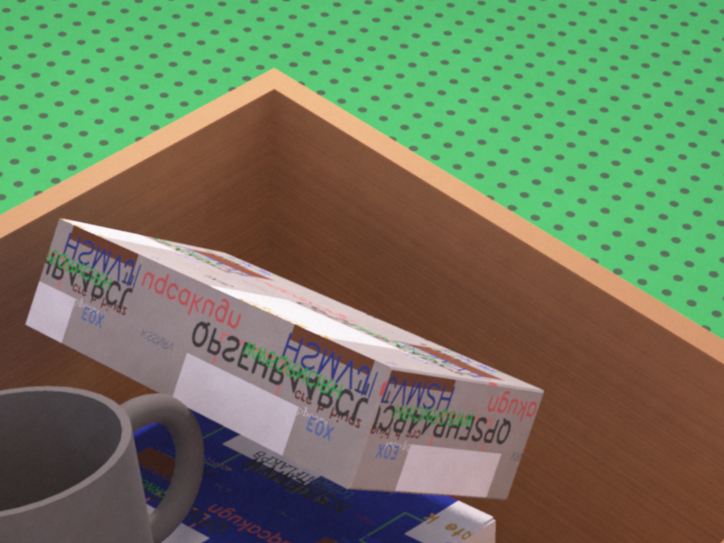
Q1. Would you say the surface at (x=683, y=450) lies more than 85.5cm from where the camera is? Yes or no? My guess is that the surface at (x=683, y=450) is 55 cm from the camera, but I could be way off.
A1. No.

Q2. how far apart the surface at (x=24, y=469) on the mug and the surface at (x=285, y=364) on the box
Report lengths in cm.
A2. 9.6cm.

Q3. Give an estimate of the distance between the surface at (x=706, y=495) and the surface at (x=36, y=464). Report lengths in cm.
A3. 25.8cm.

